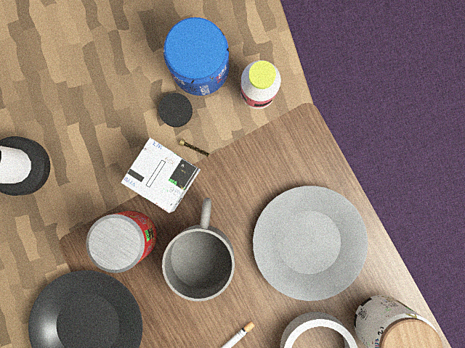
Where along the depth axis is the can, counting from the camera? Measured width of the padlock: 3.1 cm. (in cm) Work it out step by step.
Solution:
True size: about 6.3 cm
Edge pixels: (114, 214), (128, 269)
Apparent size = sqrt((128 - 114)^2 + (269 - 214)^2) = 57 px
Focal length: about 640 px
Distance = focal length * true size / apparent size = 640 * 6.3 / 57 = 70.7 cm
